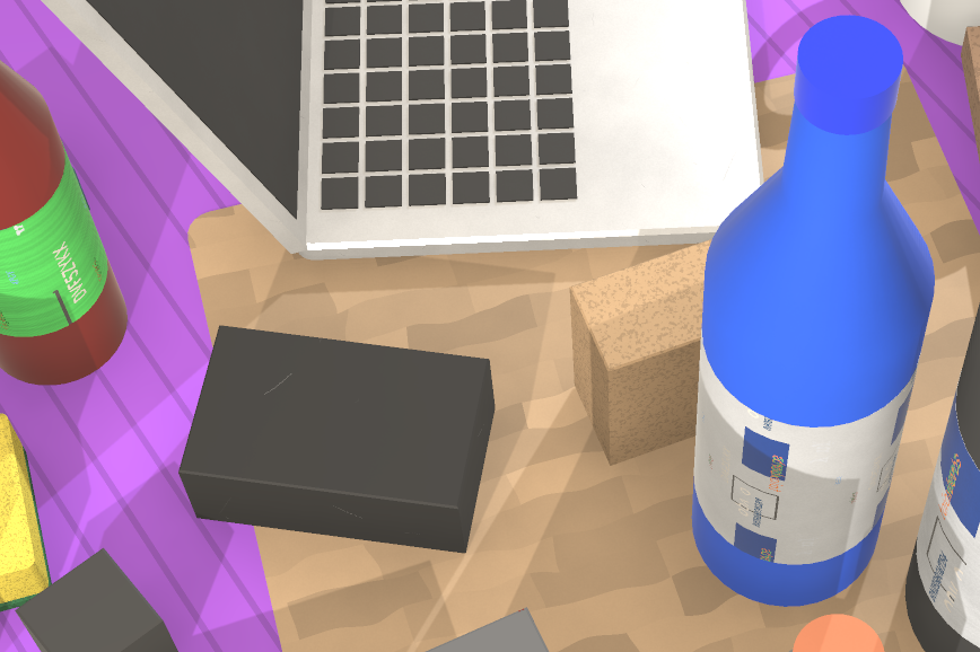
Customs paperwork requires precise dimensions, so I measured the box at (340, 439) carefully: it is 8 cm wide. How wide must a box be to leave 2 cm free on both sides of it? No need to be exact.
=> 12 cm
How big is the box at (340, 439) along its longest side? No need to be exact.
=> 12 cm
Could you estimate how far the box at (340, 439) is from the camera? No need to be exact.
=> 87 cm
